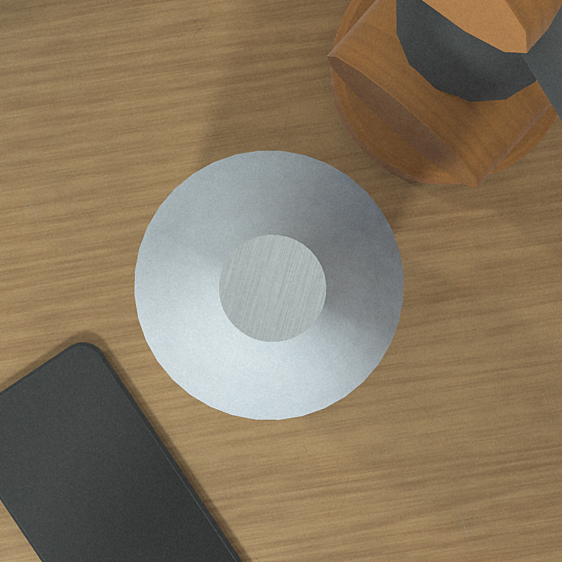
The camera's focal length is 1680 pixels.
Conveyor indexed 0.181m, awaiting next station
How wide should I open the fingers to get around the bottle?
about 0.087m
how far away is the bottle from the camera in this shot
about 0.469m
